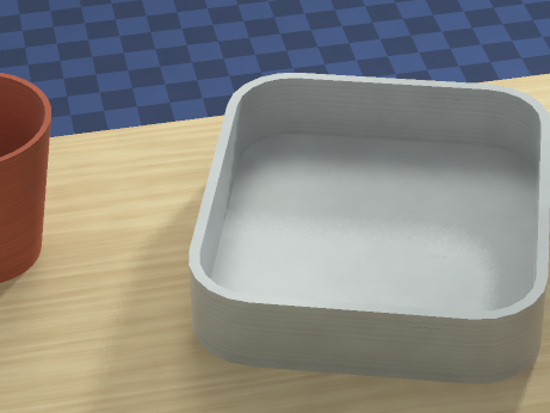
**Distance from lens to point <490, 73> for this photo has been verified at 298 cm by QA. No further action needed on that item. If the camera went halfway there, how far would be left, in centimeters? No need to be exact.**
149 cm

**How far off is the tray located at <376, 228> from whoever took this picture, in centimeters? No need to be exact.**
around 124 cm

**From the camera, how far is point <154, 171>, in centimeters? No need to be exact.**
around 130 cm

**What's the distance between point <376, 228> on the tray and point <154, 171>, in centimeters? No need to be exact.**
around 17 cm

